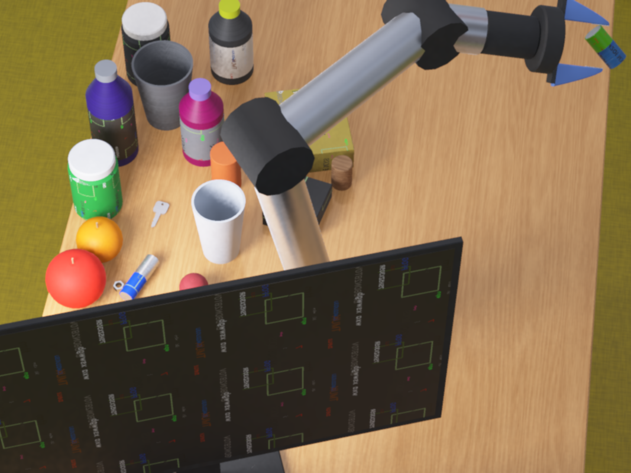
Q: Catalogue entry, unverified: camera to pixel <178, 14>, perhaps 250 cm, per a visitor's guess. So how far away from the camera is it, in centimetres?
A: It's 279 cm away.
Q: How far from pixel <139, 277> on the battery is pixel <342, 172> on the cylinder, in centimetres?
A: Estimated: 32 cm.
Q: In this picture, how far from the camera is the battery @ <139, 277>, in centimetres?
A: Depth: 248 cm.
